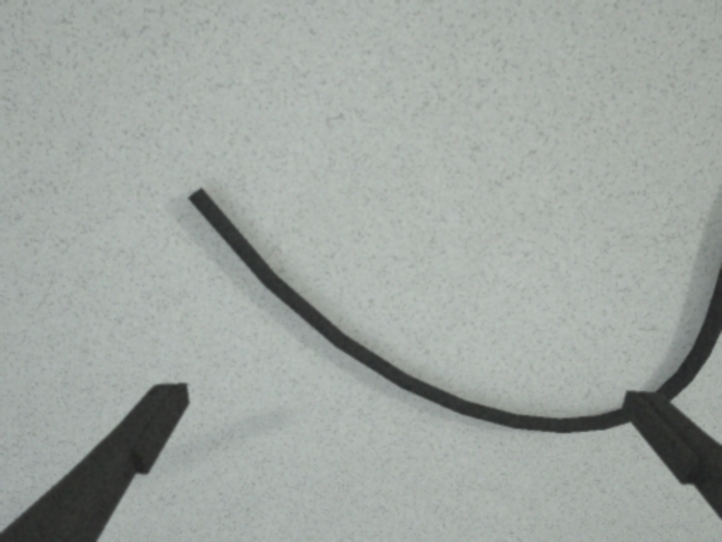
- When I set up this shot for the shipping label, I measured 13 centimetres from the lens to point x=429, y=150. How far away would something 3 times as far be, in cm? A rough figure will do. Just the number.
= 39
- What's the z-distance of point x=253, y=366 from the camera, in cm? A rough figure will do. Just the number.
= 15
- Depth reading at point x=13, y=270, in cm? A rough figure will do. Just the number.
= 14
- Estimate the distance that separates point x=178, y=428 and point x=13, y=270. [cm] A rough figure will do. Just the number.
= 8
